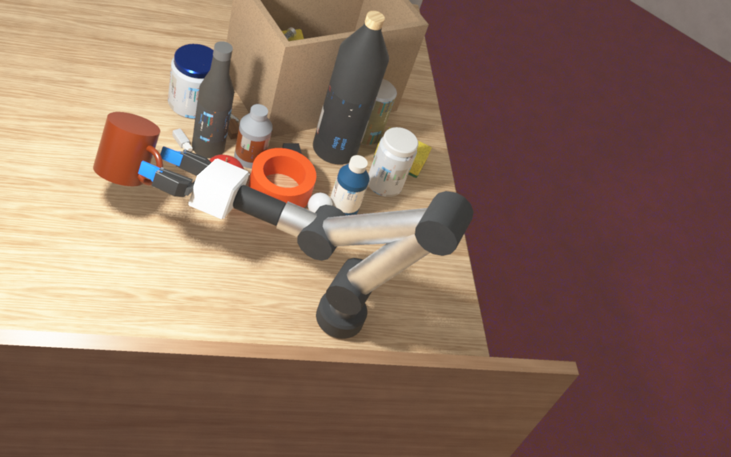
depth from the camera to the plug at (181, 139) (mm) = 1552
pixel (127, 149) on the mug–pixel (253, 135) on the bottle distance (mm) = 263
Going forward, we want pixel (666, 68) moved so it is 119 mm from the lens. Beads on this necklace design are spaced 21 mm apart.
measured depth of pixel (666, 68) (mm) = 3280
